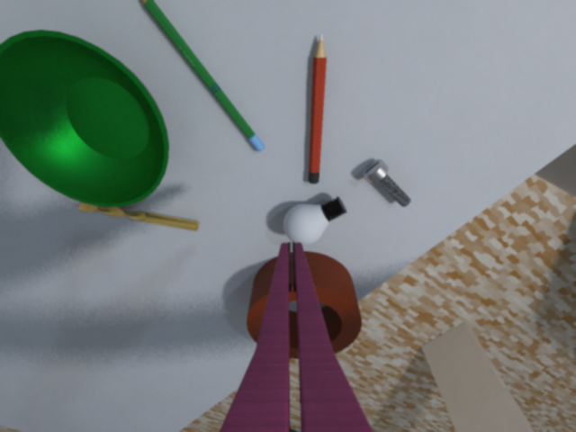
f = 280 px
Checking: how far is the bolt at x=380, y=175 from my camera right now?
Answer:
8.7 inches
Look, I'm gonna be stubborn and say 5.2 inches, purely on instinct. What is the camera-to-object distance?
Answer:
8.7 inches
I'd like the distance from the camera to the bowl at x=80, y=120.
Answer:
8.6 inches
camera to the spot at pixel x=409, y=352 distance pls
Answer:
57.5 inches
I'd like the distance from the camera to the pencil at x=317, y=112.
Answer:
8.1 inches
